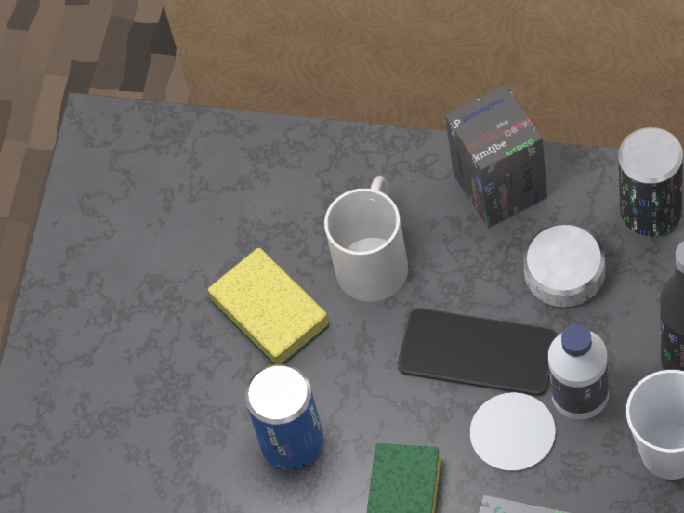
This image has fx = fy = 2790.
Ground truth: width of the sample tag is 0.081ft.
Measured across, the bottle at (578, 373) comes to 0.2ft.
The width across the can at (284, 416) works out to 0.2ft.
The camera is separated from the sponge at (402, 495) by 9.2ft.
